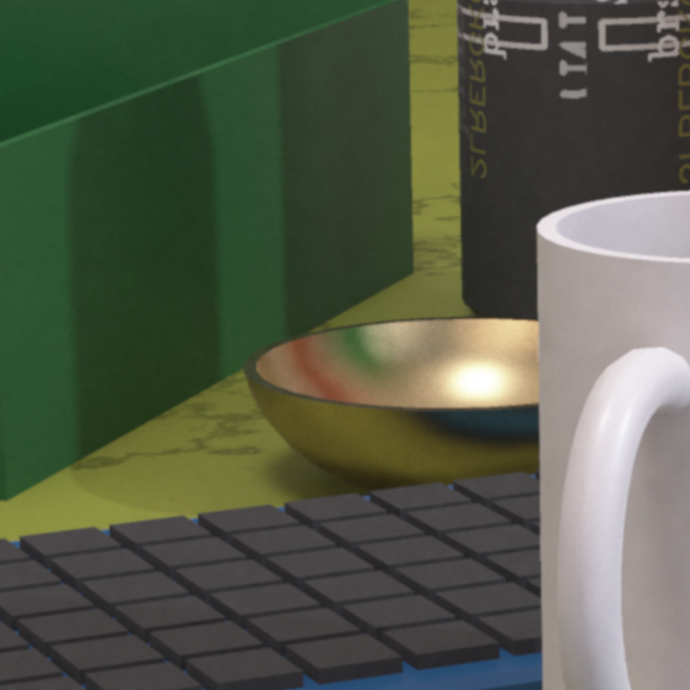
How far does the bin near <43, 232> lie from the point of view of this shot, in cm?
Approximately 89 cm
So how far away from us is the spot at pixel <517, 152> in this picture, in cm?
Approximately 102 cm
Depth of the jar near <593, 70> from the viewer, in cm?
Approximately 101 cm
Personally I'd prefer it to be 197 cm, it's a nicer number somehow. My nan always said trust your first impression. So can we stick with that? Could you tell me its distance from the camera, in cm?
Approximately 101 cm
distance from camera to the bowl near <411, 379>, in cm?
Approximately 92 cm
